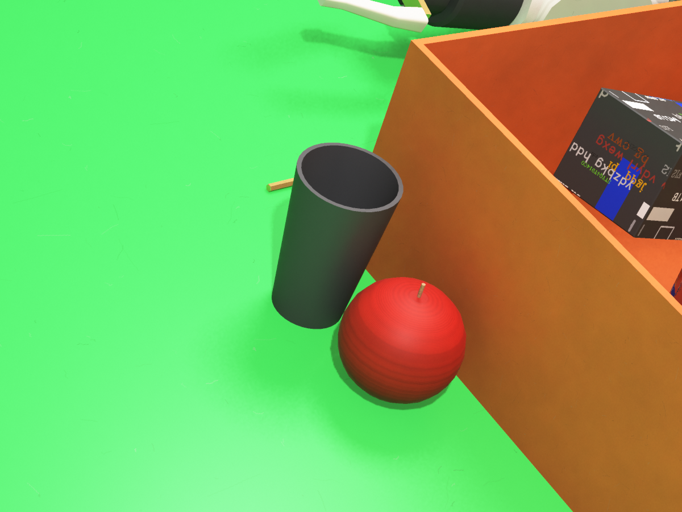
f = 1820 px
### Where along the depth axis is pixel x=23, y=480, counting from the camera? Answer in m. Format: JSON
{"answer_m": 1.023}

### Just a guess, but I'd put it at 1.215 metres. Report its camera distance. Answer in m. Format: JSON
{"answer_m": 1.023}

